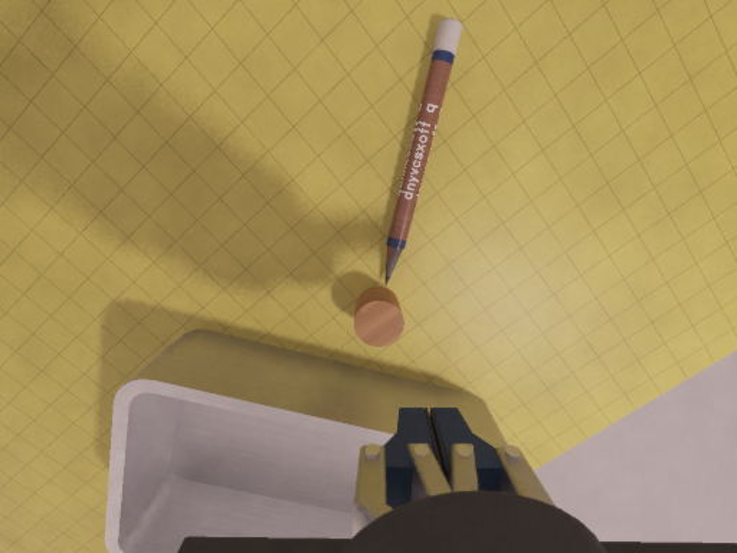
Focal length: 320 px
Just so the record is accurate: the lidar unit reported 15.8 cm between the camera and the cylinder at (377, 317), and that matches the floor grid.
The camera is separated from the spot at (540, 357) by 19.1 cm.
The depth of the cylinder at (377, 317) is 15.8 cm.
